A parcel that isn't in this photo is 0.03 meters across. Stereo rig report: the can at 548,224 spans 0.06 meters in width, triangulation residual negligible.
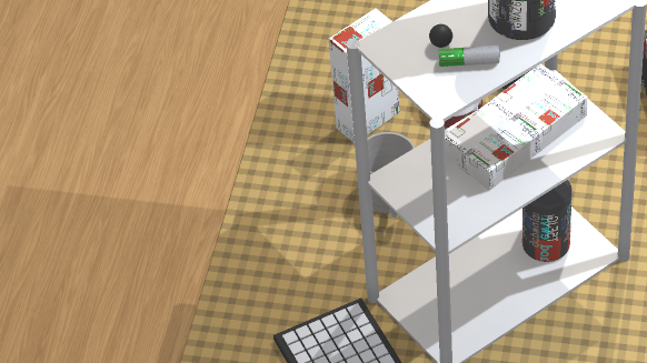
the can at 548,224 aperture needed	0.06 meters
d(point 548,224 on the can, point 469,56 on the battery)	0.42 meters
